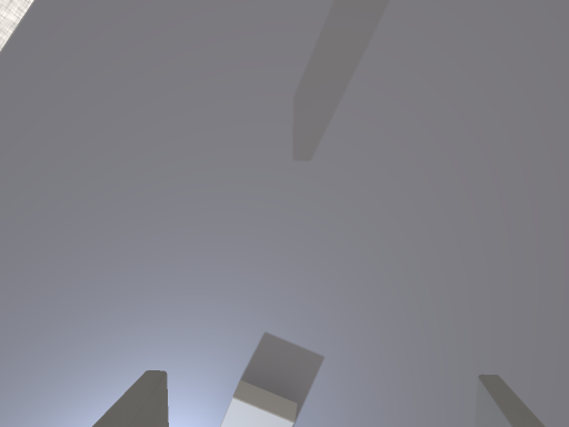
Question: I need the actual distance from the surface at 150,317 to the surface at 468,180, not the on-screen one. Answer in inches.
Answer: 5.4 in

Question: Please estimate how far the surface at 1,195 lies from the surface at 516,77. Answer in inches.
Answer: 8.1 in

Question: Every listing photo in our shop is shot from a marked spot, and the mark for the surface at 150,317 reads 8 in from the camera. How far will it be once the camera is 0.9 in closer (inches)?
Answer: 7.1 in

